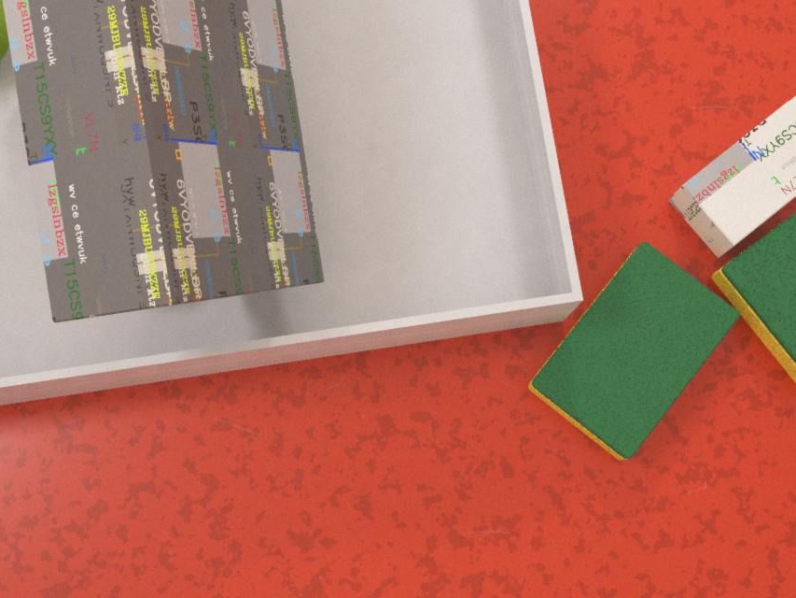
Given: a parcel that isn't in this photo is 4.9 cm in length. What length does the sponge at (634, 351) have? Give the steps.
Distance ≈ 68.5 cm
Edge pixels: (576, 425), (691, 276)
Span in pixels = √((691 - 576)² + (425 - 276)²) = 188 px
Focal length ≈ 1190 px
Physical span = distance × span in pixels / focal length = 68.5 × 188 / 1190 = 10.8 cm
